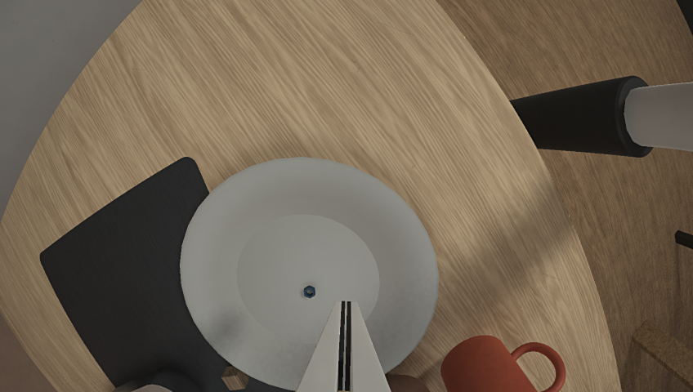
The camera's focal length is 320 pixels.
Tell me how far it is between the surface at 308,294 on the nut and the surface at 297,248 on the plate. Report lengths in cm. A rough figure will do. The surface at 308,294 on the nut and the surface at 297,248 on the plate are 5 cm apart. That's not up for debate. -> 5 cm
